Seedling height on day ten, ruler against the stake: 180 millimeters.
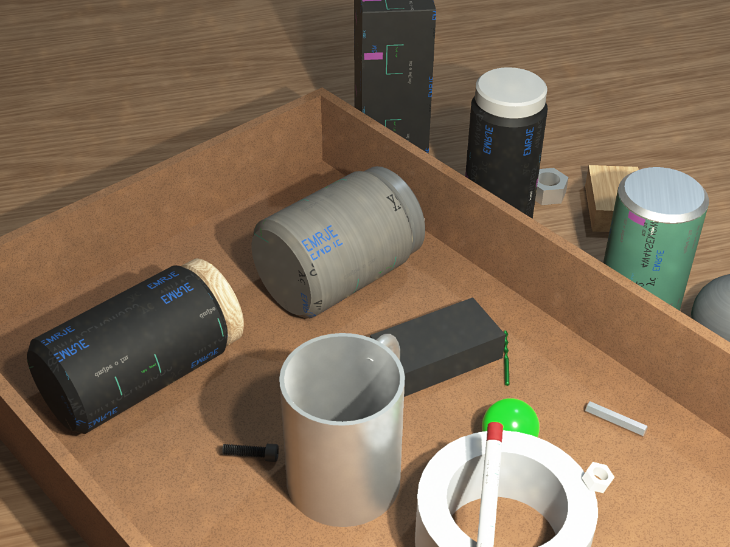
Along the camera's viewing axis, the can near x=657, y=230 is 789 millimeters out.
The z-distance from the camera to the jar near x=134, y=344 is 757 millimeters.
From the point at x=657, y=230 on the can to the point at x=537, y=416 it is 160 millimeters.
